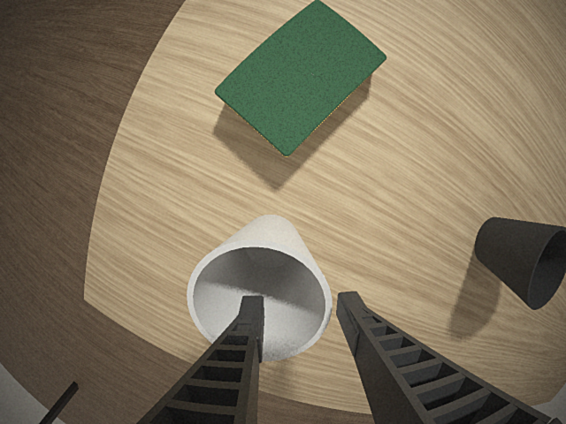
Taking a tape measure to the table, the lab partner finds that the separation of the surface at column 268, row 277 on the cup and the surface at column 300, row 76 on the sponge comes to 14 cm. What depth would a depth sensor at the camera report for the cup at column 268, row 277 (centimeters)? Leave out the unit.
18
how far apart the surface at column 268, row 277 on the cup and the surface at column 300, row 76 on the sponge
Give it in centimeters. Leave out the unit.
14
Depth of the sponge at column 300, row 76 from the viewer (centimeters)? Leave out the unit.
14
